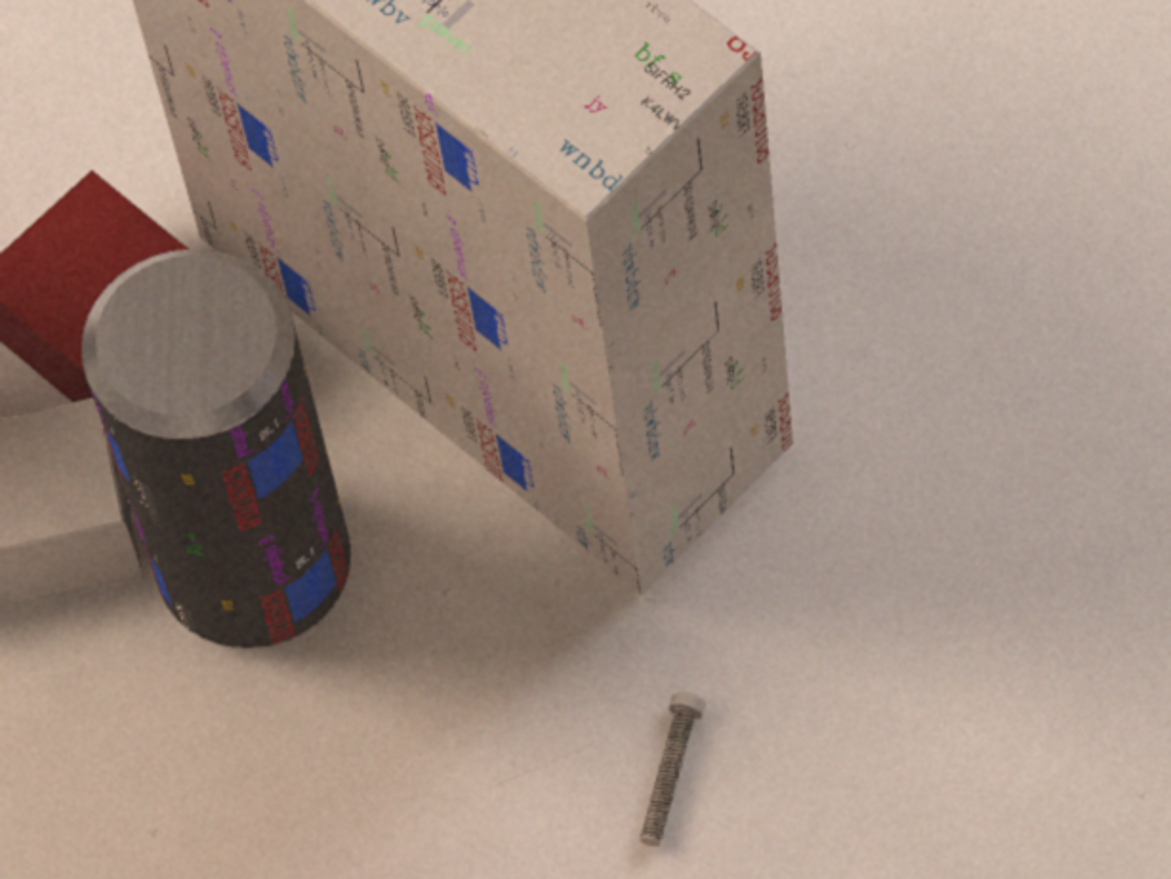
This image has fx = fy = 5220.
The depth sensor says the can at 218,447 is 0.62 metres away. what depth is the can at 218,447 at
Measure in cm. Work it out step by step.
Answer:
Depth = 62.0 cm (given)
Answer: 62.0 cm
